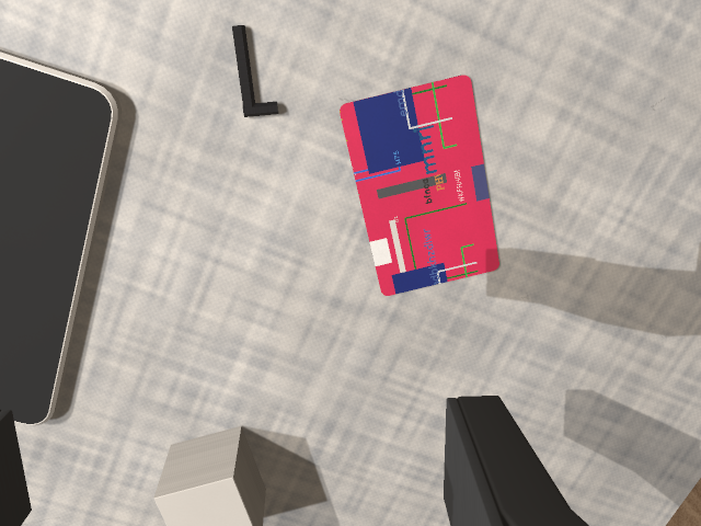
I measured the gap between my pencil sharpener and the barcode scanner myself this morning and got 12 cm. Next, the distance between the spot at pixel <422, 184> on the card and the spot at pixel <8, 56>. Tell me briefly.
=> approx 16.5 cm
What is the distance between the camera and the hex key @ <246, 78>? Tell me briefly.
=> Roughly 24.2 cm from the viewpoint.
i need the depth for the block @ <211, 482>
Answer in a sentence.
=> The camera is 26.6 cm from the block @ <211, 482>.
